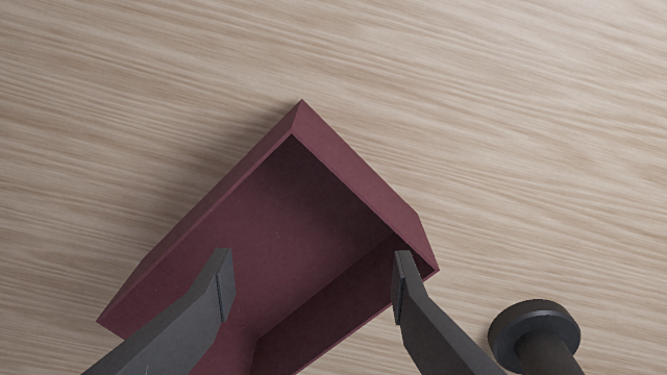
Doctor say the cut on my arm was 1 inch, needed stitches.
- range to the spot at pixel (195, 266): 15.6 inches.
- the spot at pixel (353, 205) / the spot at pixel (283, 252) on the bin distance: 3.3 inches.
